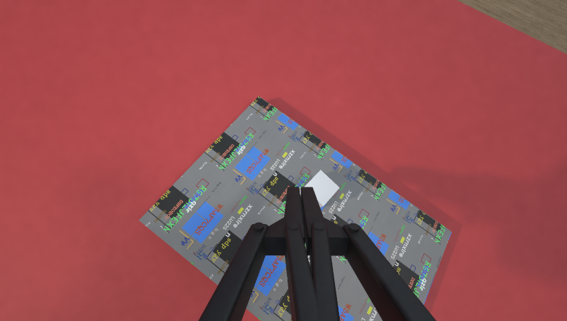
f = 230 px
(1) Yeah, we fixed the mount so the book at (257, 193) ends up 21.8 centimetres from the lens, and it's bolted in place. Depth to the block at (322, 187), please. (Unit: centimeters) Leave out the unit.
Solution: 20.4
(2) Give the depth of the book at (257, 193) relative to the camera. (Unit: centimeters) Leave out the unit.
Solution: 21.8
